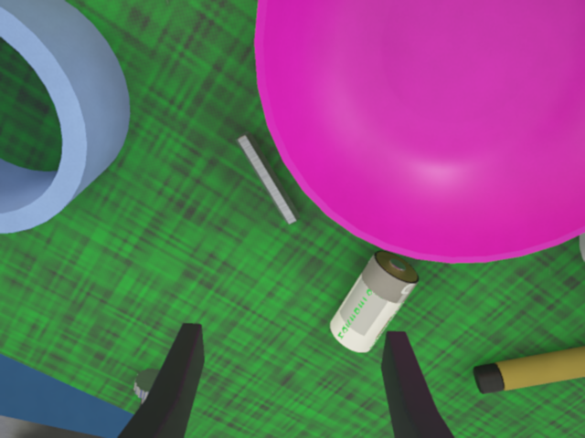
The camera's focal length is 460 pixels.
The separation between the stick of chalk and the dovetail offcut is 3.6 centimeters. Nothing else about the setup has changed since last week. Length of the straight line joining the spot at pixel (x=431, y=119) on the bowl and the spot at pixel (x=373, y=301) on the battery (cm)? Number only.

9.2

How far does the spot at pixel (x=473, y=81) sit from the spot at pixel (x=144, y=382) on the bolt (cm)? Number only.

24.3

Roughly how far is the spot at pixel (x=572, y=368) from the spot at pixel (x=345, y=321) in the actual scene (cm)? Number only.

13.7

